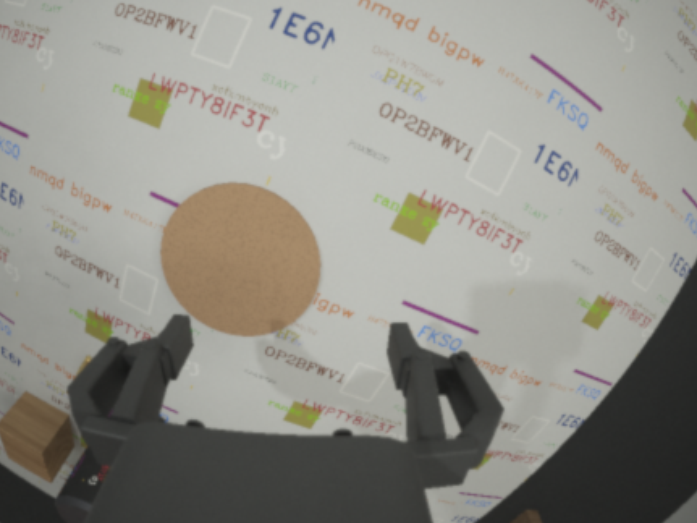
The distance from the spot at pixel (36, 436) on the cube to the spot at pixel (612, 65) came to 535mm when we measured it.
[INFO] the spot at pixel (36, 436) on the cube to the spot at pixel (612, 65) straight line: 535mm
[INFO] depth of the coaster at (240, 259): 220mm
